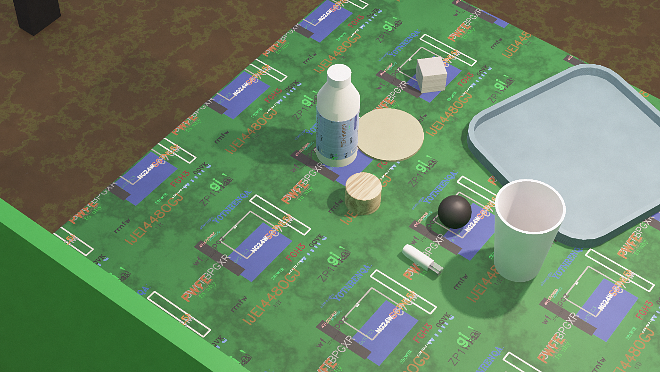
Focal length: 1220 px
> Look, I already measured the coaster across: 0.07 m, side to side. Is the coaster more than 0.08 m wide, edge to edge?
no
